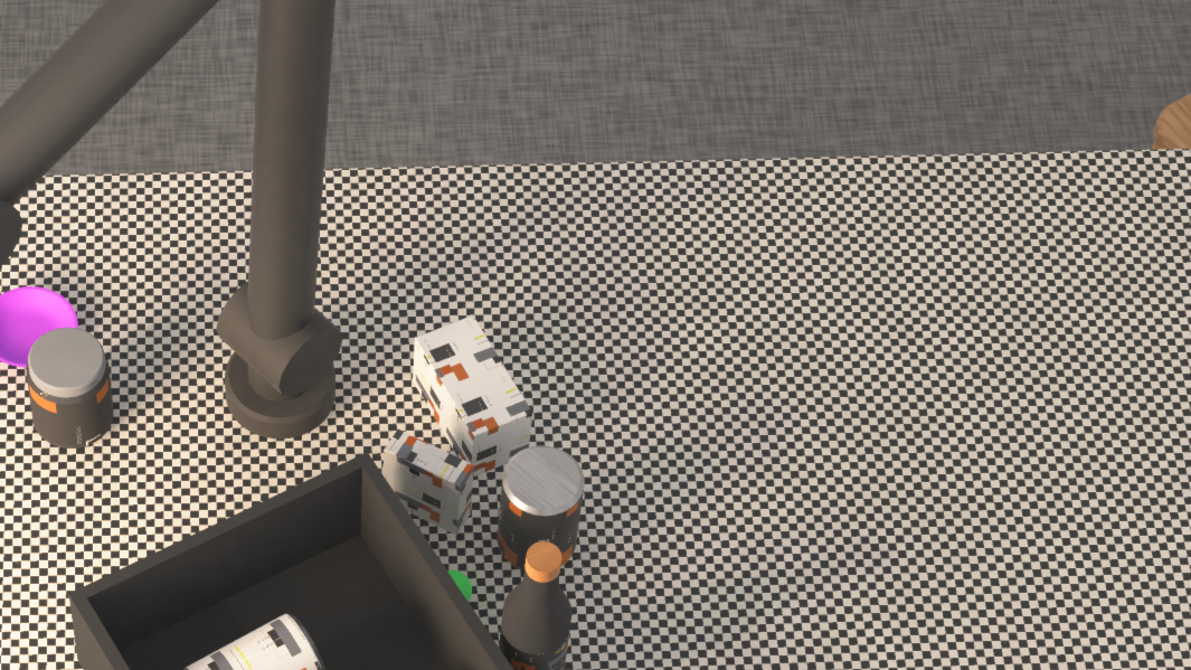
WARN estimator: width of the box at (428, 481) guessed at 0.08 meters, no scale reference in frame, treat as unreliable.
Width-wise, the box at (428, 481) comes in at 0.09 meters.
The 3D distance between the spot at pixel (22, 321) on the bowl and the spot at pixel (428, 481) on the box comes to 0.45 meters.
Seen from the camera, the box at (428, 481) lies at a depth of 2.88 meters.
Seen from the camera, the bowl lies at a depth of 3.04 meters.
